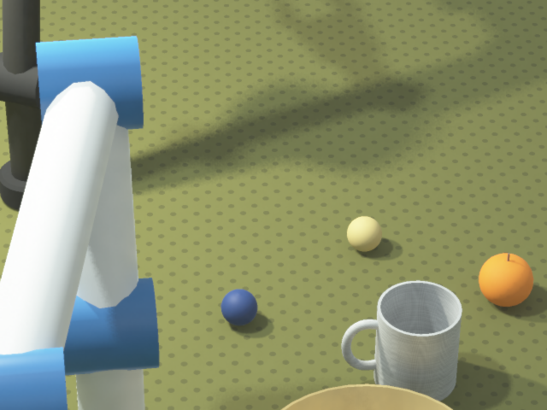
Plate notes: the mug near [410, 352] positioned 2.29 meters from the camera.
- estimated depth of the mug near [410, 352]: 2.29 meters
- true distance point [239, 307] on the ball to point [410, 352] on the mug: 0.24 meters
